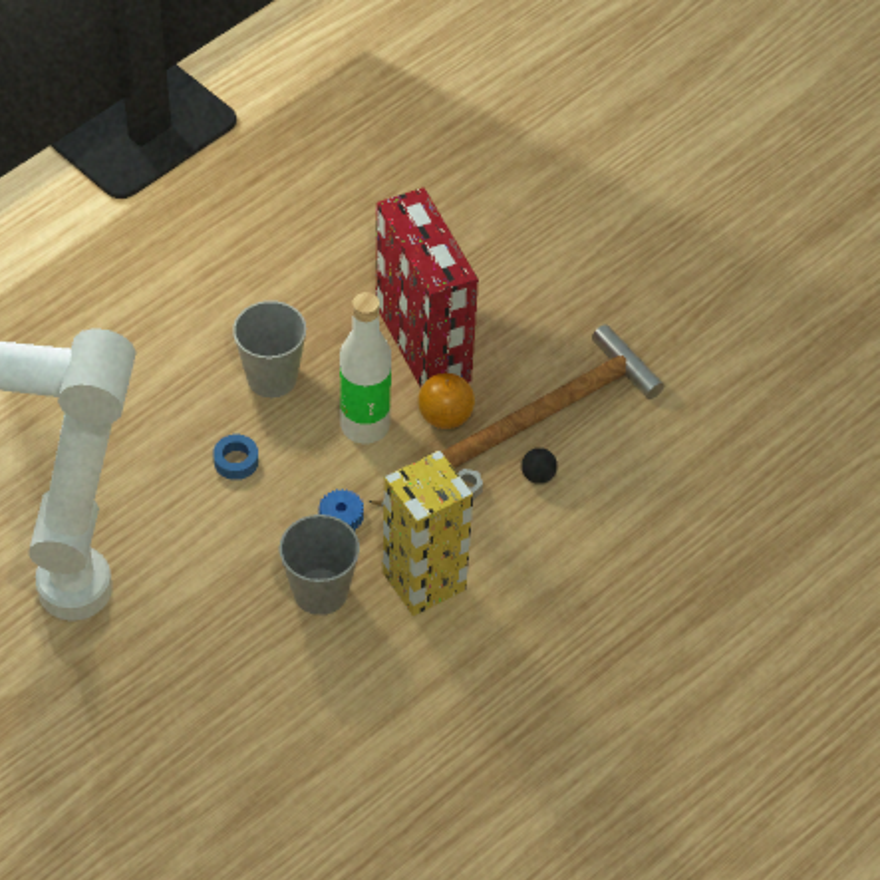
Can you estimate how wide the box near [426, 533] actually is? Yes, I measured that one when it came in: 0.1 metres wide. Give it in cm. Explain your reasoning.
Real span = 10.0 cm (as stated)
There's nothing to calculate: the width is 10.0 cm.
